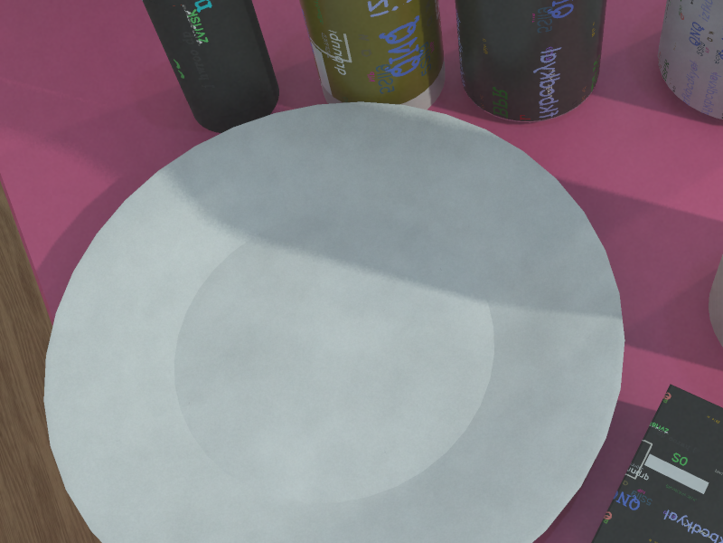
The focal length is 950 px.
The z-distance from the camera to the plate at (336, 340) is 446 mm.
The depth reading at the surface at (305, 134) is 495 mm.
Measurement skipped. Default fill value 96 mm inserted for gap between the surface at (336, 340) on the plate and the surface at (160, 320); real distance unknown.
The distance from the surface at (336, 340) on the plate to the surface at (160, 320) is 88 mm.
